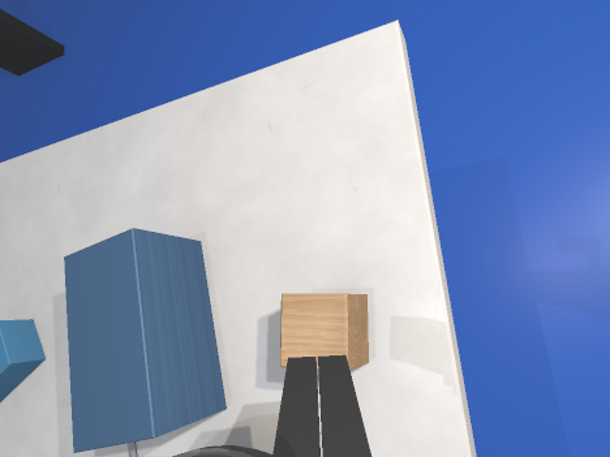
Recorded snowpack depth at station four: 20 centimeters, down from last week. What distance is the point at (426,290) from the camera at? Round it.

25 centimeters, roughly.

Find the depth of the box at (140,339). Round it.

Maybe 25 centimeters.

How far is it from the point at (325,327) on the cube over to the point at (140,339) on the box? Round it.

Just about 11 centimeters.

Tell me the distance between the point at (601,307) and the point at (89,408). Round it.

I'd say 97 centimeters.

